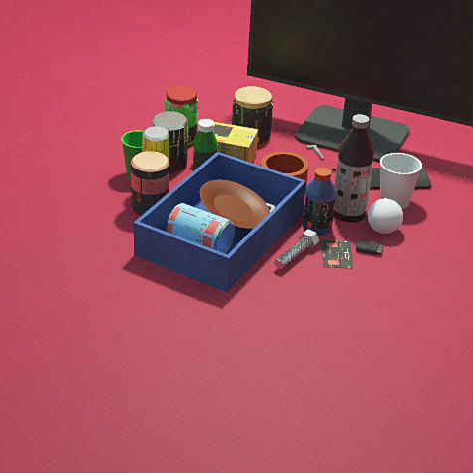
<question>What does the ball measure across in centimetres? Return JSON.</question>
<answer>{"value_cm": 6}</answer>
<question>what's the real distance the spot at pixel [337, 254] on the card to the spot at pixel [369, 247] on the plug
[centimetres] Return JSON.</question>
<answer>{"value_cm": 6}</answer>
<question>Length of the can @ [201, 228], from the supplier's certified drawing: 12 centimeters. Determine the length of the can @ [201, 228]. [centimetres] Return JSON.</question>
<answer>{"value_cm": 12}</answer>
